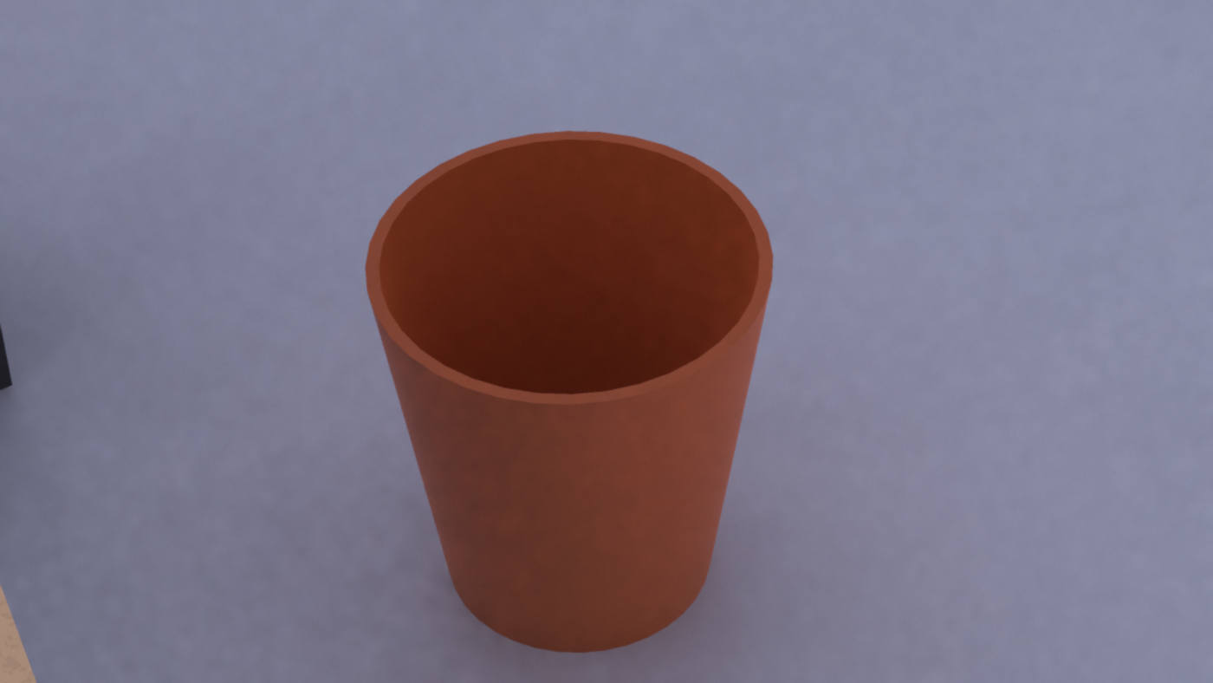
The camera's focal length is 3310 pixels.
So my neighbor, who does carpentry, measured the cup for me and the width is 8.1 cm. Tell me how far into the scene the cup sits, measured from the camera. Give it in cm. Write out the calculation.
True size: about 8.1 cm (your figure)
Endpoints: (409, 437), (759, 335)
Size in pixels = sqrt((759 - 409)^2 + (437 - 335)^2) = 365 px
Depth = focal length * true size / size in pixels = 3310 * 8.1 / 365 = 73.5 cm
